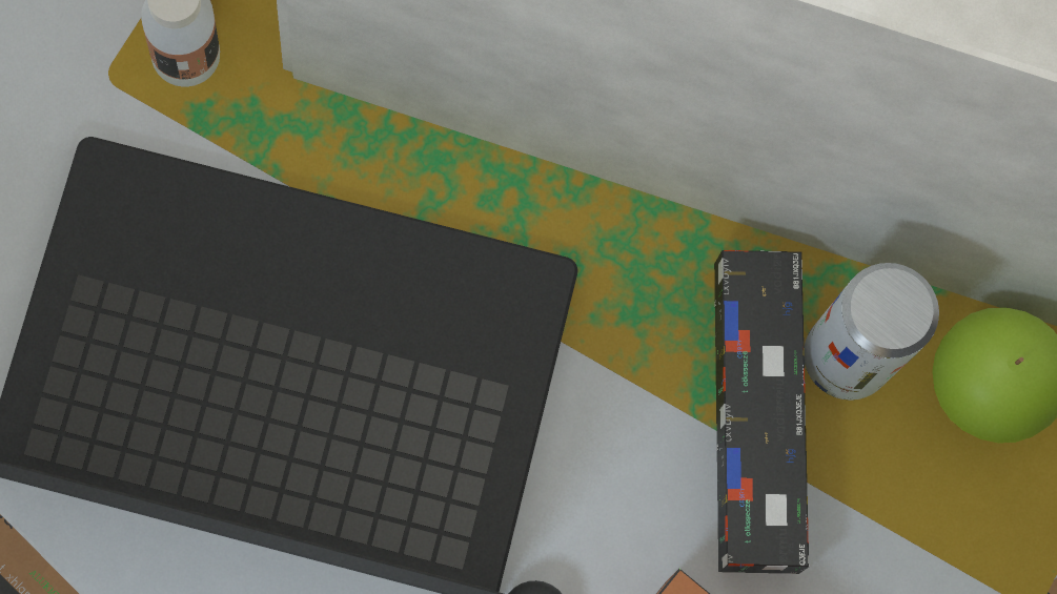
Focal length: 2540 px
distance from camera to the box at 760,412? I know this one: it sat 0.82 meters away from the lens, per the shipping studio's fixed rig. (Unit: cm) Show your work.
Distance from the camera ≈ 82.0 cm (given)
So the depth is 82.0 cm.
